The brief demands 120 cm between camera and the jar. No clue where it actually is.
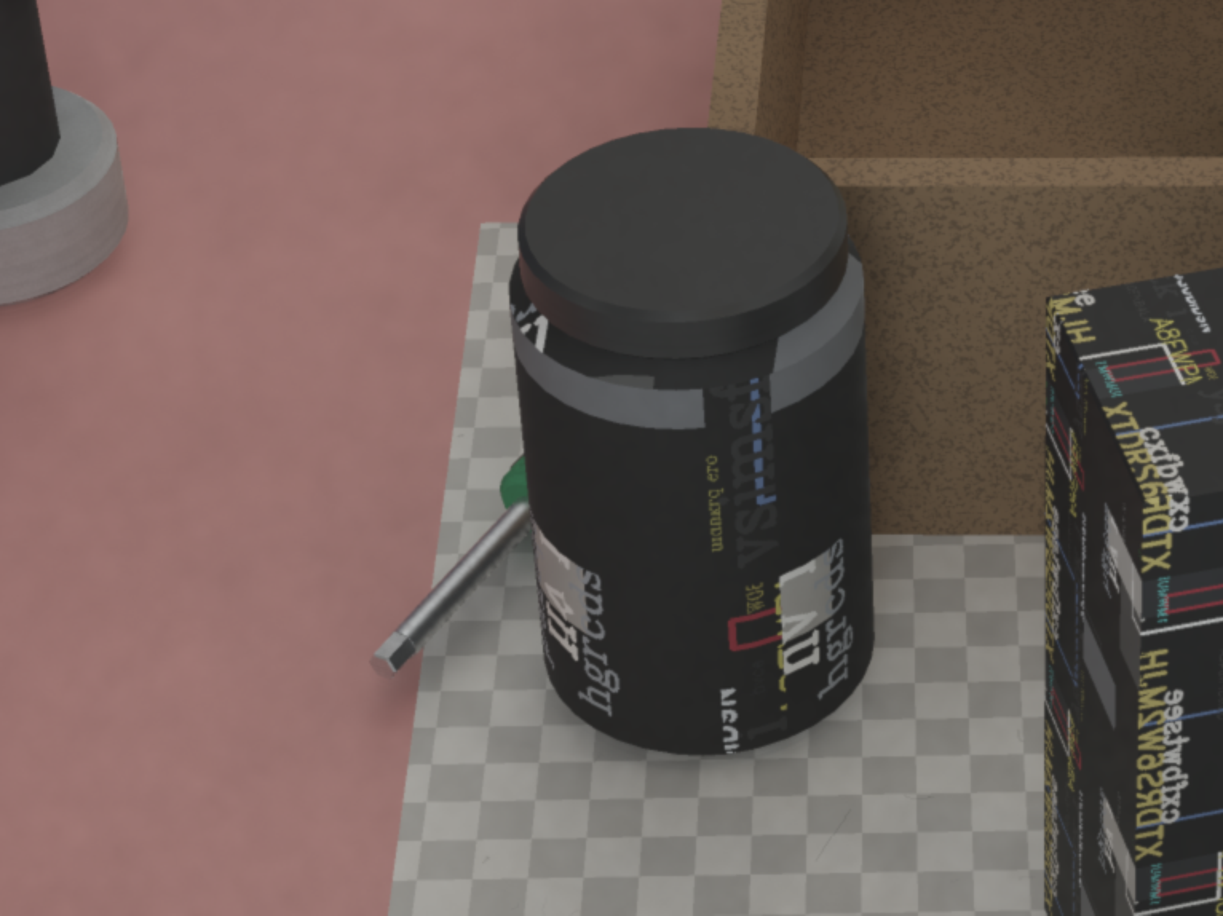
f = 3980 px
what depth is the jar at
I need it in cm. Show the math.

Actual size ≈ 8.7 cm
Edges: (524, 449), (867, 434)
Size in the image = √((867 − 524)² + (449 − 434)²) = 343 px
Depth = focal length × actual size / size in the image = 3980 × 8.7 / 343 = 101.0 cm
